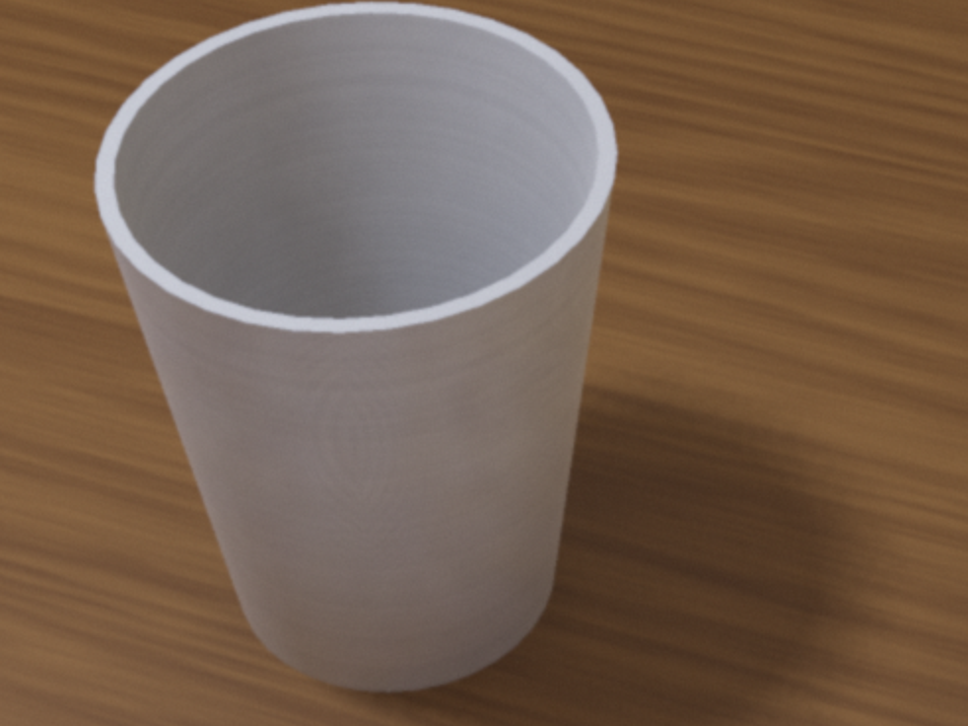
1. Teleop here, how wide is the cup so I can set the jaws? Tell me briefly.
The physical width of the cup comes out to 78 mm.
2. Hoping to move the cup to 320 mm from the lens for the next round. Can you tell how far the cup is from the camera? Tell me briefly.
The distance from the camera to the cup is 456 mm.
